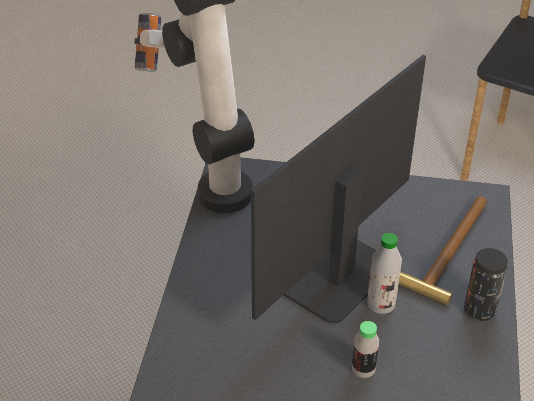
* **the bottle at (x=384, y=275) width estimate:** 0.2 ft
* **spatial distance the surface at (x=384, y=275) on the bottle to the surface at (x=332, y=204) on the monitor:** 0.6 ft
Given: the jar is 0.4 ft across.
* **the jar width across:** 0.4 ft
